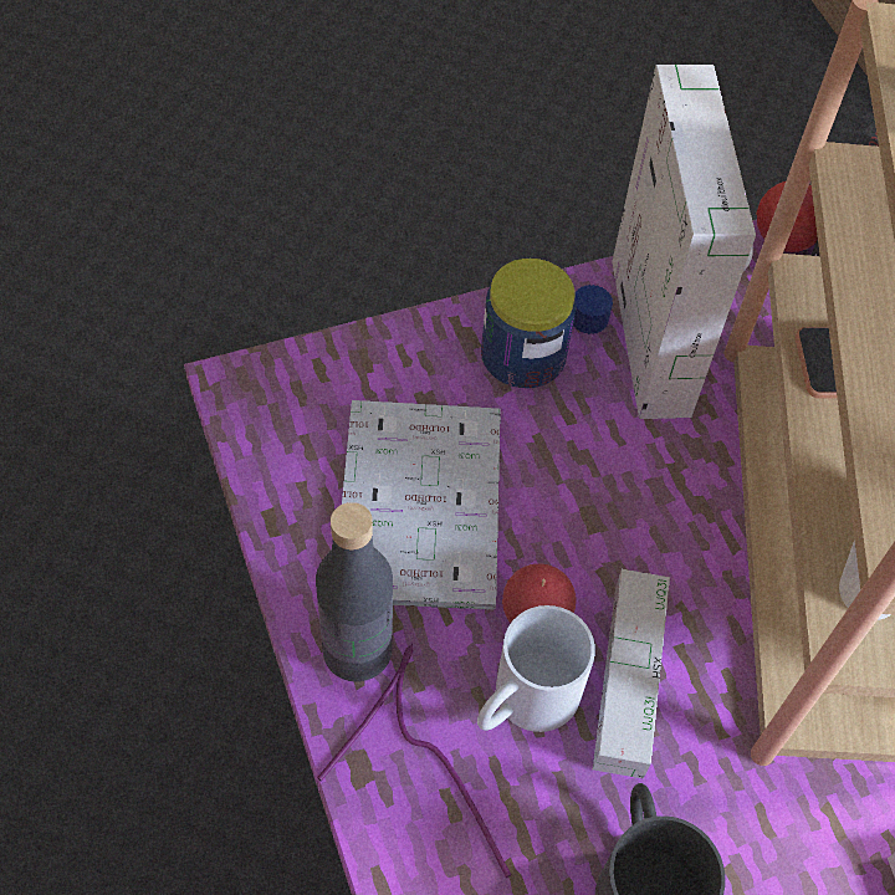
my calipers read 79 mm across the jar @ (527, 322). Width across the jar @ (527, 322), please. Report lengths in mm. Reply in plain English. From what you told me, 79 mm.
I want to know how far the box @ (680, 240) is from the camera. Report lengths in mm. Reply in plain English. It's 1065 mm away.
